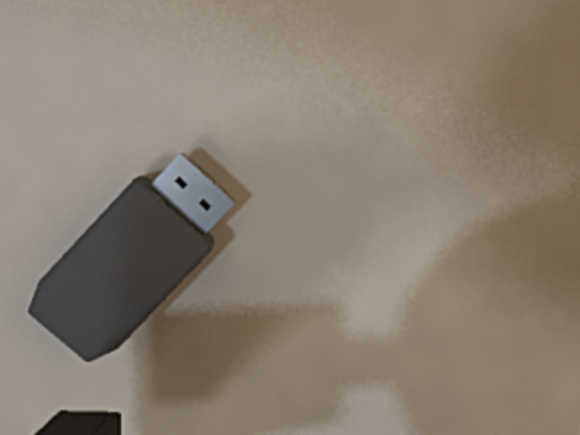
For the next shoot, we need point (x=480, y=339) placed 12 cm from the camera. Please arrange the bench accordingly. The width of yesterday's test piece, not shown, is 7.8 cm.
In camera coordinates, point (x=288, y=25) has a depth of 14.1 cm.
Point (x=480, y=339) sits 15.1 cm from the camera.
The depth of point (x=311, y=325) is 15 cm.
